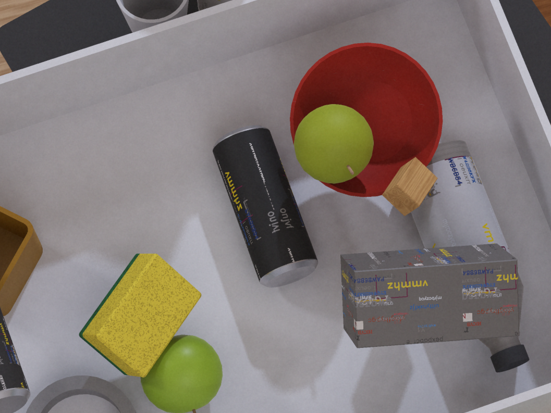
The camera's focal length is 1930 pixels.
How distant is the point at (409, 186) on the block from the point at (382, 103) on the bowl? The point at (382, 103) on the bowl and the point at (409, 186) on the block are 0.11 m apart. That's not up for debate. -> Straight line: 0.11 m.
